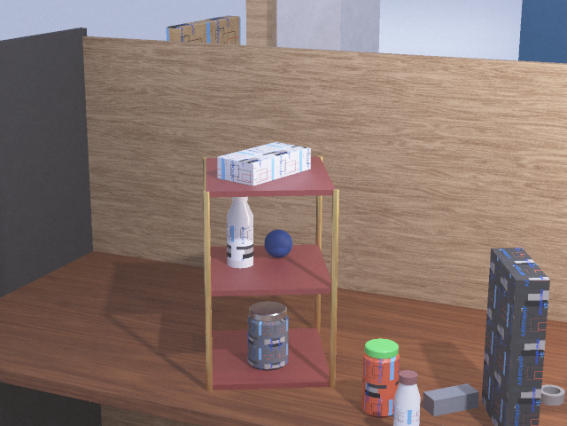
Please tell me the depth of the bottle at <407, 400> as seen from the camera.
~169 centimeters

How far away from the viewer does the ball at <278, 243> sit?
~203 centimeters

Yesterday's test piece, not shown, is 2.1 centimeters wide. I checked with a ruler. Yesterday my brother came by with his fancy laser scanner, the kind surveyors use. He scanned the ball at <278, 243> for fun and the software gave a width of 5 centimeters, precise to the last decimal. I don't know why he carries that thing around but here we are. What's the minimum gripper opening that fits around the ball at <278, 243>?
5 centimeters

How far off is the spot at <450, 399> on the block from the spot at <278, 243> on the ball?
~42 centimeters

